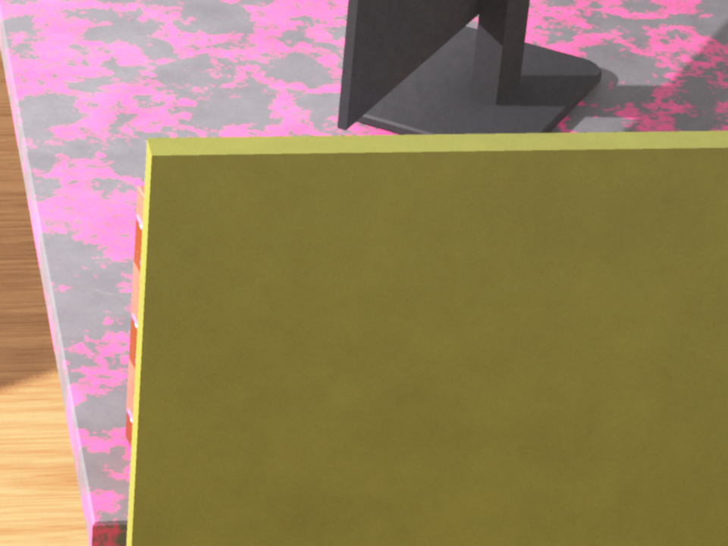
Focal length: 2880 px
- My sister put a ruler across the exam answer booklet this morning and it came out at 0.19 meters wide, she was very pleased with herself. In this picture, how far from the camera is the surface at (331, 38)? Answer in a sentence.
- The distance from the camera to the surface at (331, 38) is 2.62 meters.
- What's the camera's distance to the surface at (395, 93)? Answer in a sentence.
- The camera sees the surface at (395, 93) at a depth of 2.51 meters.
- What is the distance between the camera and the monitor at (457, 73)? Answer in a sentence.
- The depth of the monitor at (457, 73) is 2.56 meters.
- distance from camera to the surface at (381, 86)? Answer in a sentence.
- The z-distance from the camera to the surface at (381, 86) is 2.31 meters.
